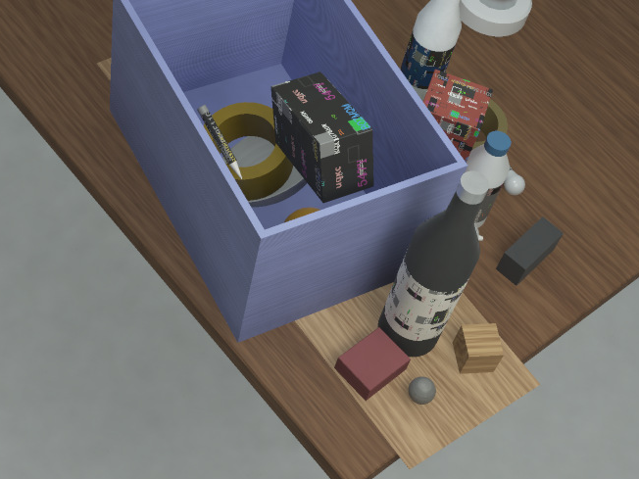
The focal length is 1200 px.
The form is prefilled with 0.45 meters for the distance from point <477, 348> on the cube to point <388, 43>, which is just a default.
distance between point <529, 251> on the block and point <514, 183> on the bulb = 0.12 meters.
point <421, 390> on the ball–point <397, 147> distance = 0.29 meters.
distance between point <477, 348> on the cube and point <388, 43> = 0.53 meters.
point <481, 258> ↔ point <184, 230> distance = 0.38 meters.
